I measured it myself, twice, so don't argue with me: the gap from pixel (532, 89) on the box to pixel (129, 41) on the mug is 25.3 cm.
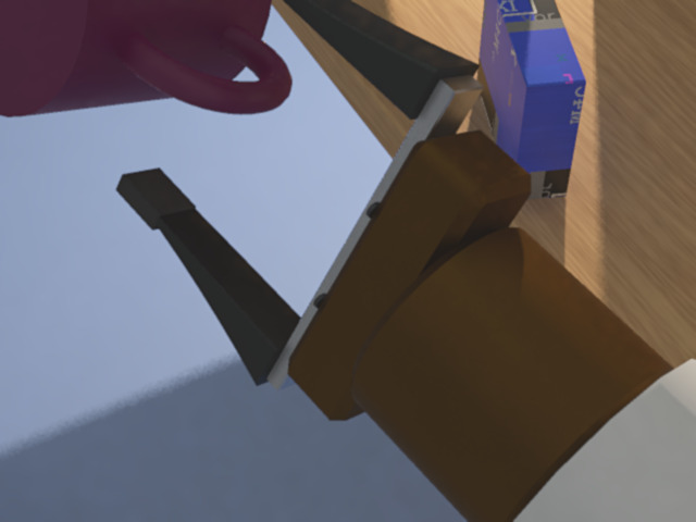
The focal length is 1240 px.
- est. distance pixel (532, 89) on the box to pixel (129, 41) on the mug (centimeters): 25.3
